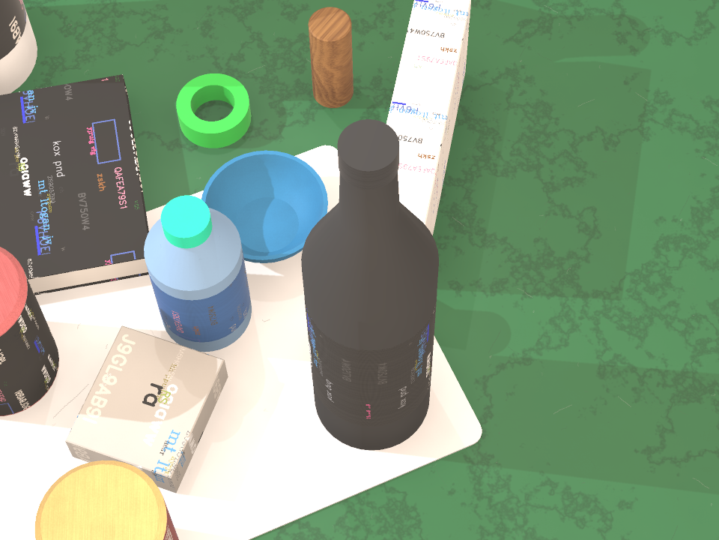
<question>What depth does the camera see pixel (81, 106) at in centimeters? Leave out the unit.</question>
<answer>107.6</answer>
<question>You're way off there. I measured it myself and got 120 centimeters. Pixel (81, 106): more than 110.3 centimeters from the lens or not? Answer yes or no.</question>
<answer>yes</answer>
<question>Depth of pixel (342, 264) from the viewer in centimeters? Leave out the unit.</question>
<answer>88.2</answer>
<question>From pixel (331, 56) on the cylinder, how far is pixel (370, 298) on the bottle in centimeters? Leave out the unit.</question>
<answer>33.2</answer>
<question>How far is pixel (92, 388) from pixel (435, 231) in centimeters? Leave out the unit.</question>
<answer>29.2</answer>
